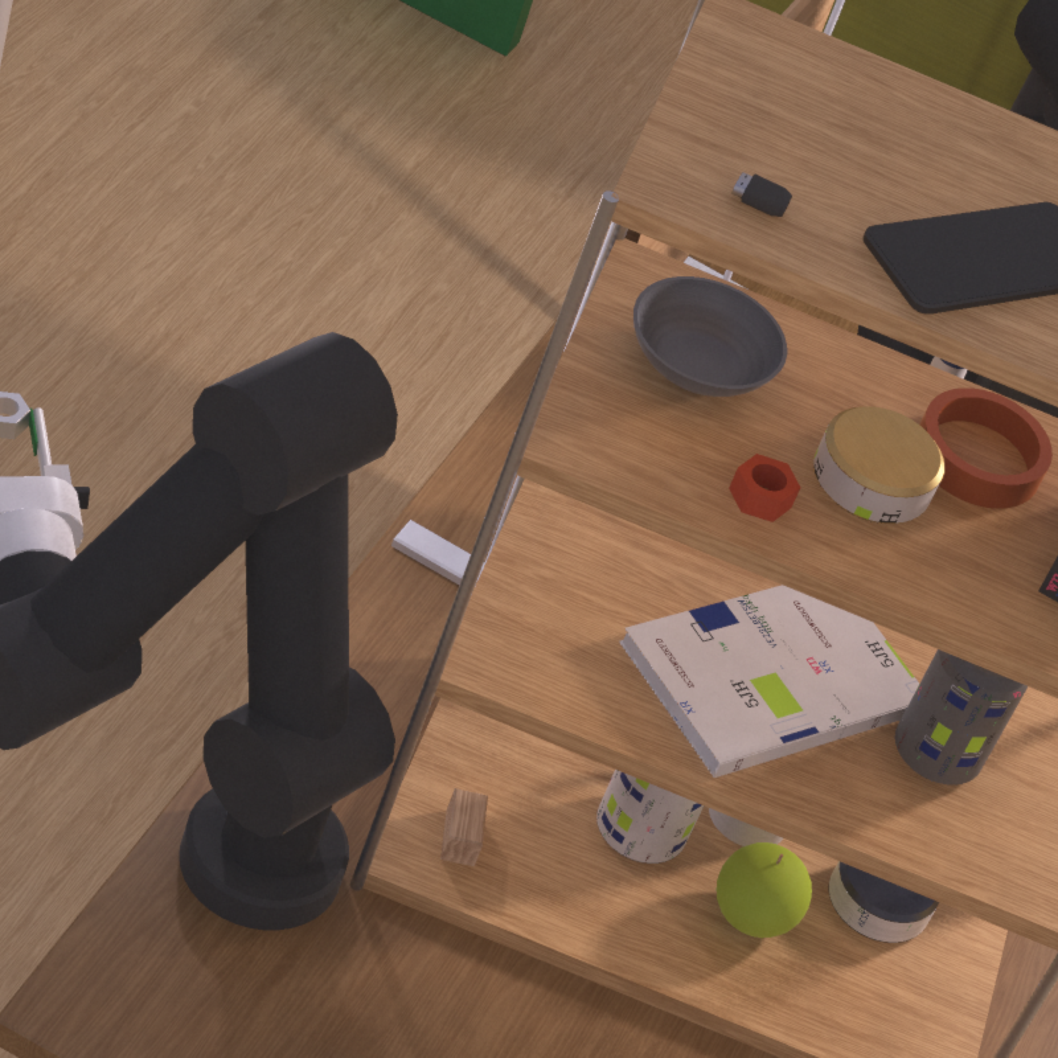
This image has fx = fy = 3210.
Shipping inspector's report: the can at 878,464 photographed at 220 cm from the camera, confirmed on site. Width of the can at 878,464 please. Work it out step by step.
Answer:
Distance = 220.0 cm, as given
Edge pixels: (823, 437), (934, 493)
Size in the image = √((934 - 823)² + (493 - 437)²) = 124 px
Physical size = distance × size in the image / focal length = 220.0 × 124 / 3210 = 8.5 cm
